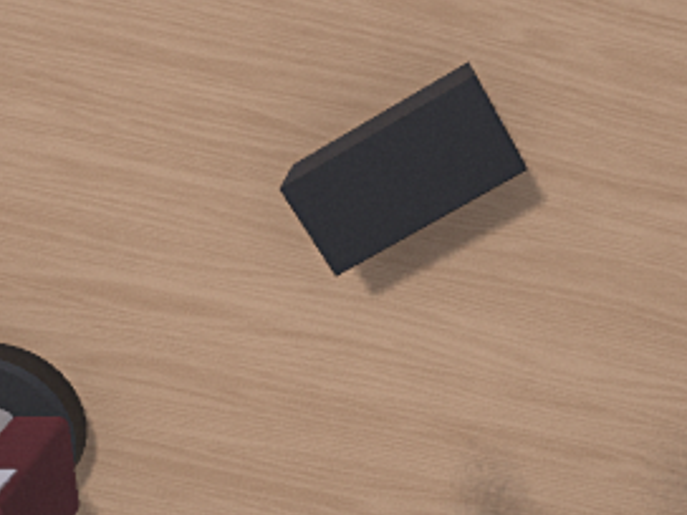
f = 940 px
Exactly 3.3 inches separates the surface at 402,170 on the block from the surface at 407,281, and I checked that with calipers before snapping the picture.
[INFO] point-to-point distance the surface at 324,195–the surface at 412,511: 7.7 inches
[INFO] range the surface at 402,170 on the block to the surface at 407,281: 3.3 inches
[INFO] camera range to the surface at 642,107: 16.7 inches
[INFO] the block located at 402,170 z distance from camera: 15.4 inches
